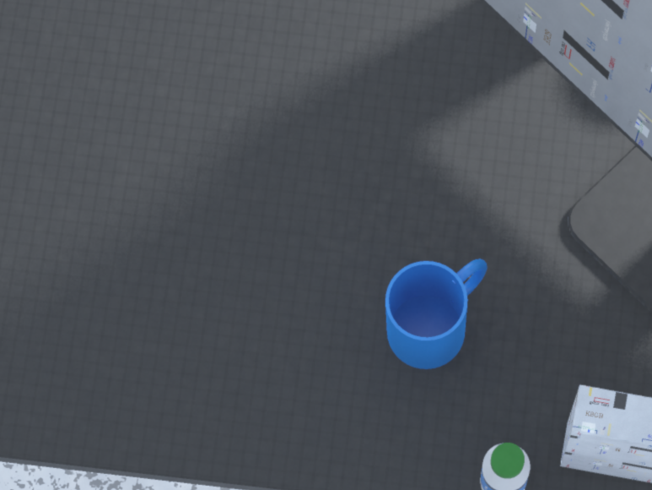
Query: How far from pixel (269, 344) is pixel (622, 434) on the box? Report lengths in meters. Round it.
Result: It's about 0.4 m.
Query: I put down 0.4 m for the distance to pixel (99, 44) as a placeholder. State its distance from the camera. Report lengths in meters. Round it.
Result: Estimated at 2.2 m.
